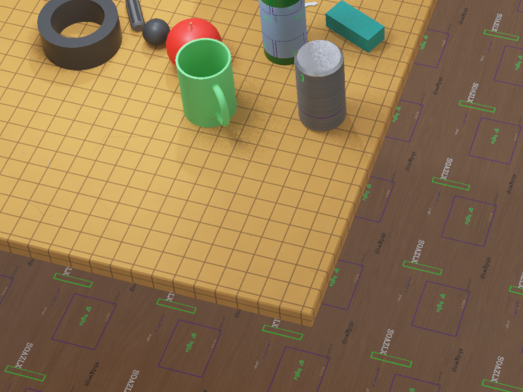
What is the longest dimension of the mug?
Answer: 0.12 meters
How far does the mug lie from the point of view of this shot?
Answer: 2.15 meters
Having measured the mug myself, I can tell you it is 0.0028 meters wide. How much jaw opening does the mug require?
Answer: 0.0028 meters can't be right. It looks like about 0.07 meters.
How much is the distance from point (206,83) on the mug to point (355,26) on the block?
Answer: 0.26 meters
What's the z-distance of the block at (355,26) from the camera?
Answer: 2.32 meters
